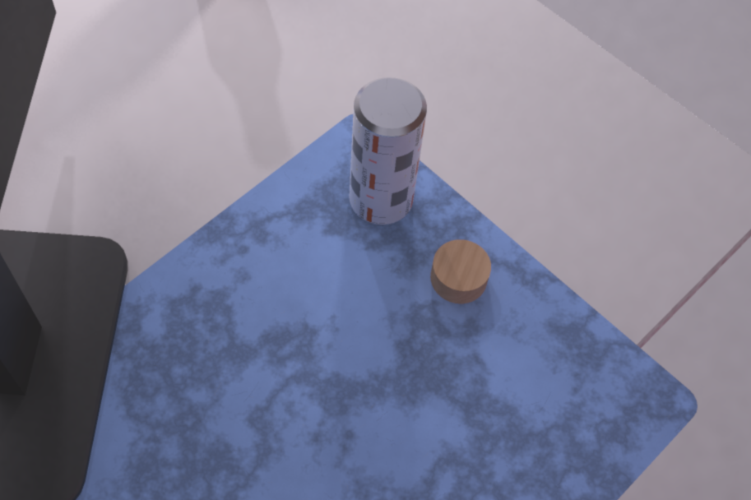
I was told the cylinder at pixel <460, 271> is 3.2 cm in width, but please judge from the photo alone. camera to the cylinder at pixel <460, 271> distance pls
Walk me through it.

True size ~ 4.3 cm
Edge pixels: (433, 264), (488, 278)
Size in the image = sqrt((488 - 433)**2 + (278 - 264)**2) = 57 px
Focal length ~ 1010 px
Distance = focal length * true size / size in the image = 1010 * 4.3 / 57 = 76.2 cm
